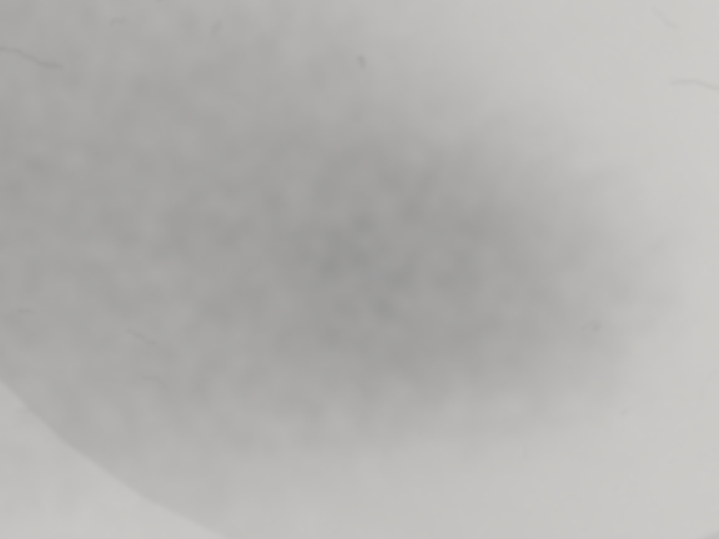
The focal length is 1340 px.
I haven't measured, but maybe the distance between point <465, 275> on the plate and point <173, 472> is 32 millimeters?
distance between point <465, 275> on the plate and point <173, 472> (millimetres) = 49
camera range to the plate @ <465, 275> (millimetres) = 169
